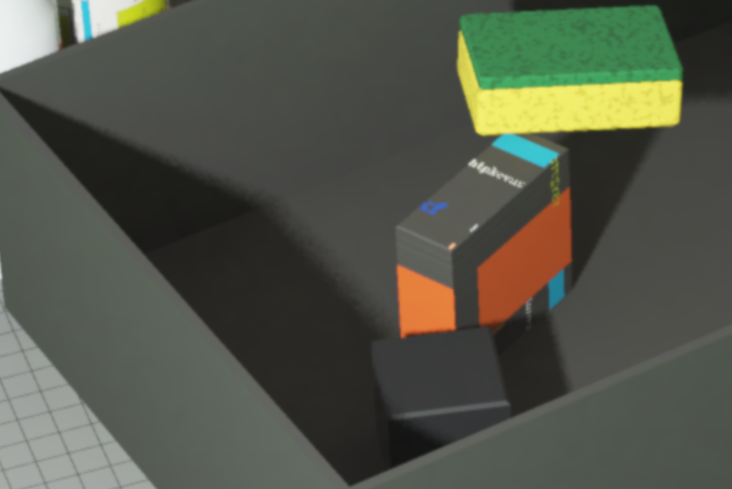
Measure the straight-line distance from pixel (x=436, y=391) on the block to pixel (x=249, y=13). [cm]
They're about 20 cm apart.
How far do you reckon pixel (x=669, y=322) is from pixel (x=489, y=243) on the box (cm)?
I get 10 cm.
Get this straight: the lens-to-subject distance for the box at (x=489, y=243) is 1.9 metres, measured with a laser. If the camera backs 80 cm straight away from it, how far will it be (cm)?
That would be 270 cm.
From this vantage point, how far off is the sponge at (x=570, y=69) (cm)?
The camera is 192 cm from the sponge at (x=570, y=69).
